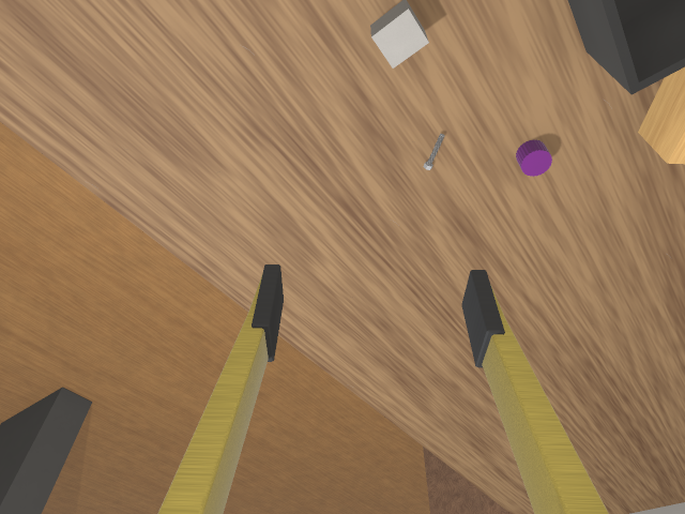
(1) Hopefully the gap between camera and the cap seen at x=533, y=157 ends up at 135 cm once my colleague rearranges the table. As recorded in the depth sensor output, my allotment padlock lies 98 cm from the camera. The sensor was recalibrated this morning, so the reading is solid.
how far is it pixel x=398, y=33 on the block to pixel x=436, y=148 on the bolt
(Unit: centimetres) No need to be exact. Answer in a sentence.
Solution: The direct distance between pixel x=398, y=33 on the block and pixel x=436, y=148 on the bolt works out to 10 cm.
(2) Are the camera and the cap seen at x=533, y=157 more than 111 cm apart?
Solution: no
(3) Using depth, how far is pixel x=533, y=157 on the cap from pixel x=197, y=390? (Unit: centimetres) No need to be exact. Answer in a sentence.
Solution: A string stretched from pixel x=533, y=157 on the cap to pixel x=197, y=390 would measure 188 cm.
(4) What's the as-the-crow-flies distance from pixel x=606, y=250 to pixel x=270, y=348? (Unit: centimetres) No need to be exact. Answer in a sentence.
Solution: A string stretched from pixel x=606, y=250 to pixel x=270, y=348 would measure 39 cm.
